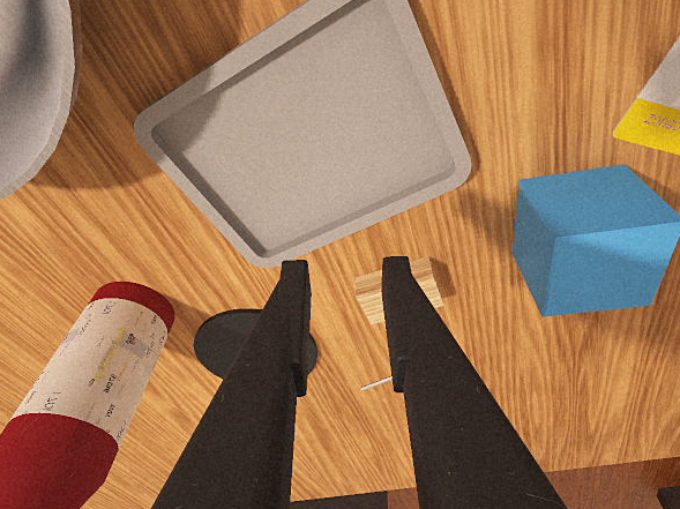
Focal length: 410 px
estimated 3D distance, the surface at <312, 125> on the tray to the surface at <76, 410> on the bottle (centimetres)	18
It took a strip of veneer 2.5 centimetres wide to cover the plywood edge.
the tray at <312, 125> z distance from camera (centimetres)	19
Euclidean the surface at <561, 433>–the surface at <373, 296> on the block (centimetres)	27
